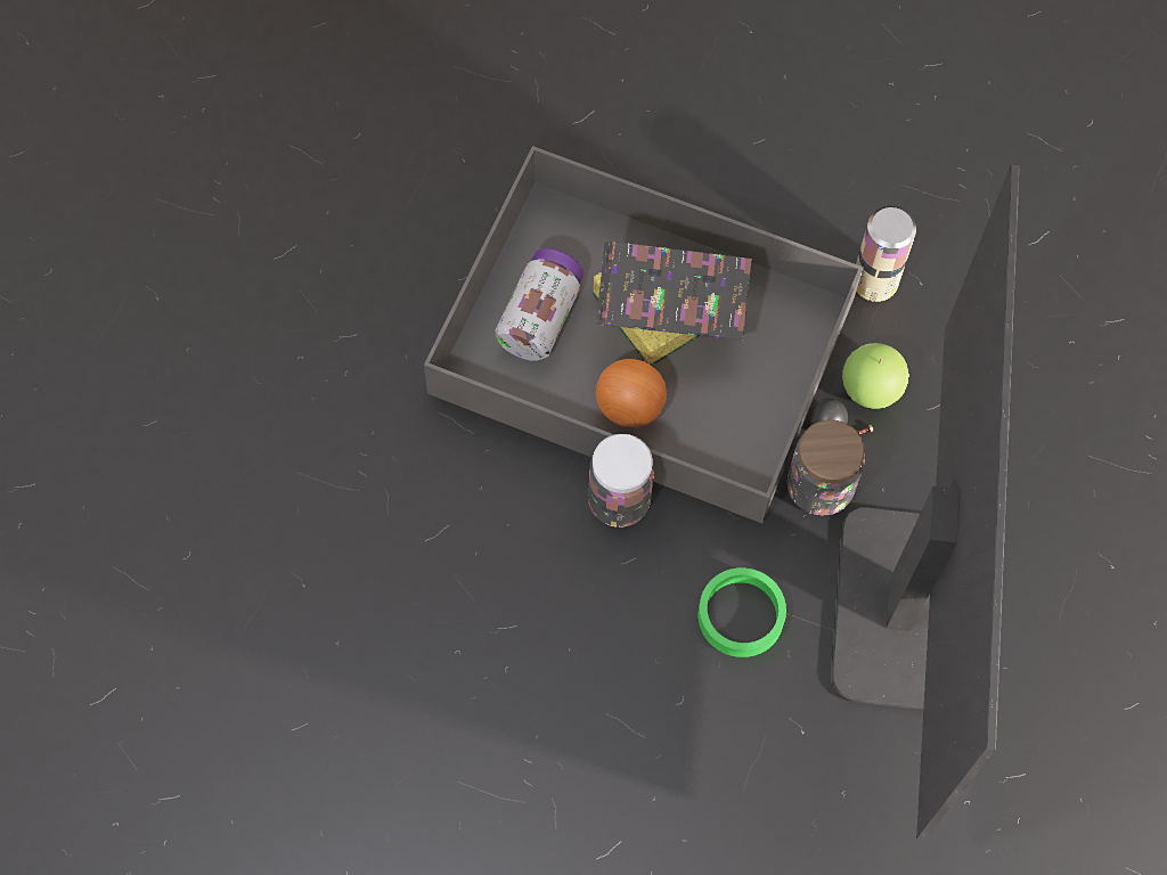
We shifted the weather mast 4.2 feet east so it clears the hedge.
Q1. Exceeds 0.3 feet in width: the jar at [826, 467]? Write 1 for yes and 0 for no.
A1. 0

